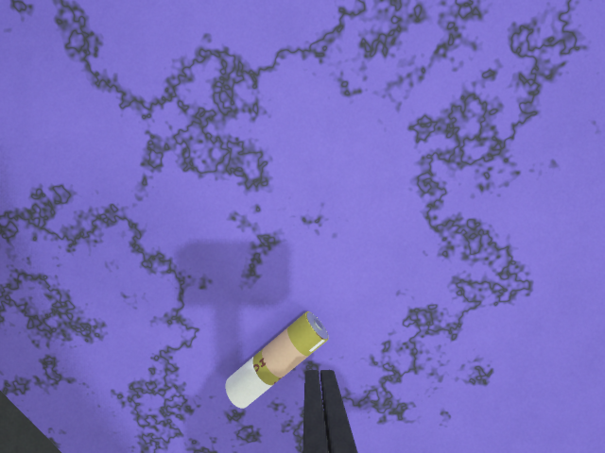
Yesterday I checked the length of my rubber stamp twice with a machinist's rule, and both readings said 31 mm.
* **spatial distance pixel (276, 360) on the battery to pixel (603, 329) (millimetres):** 206
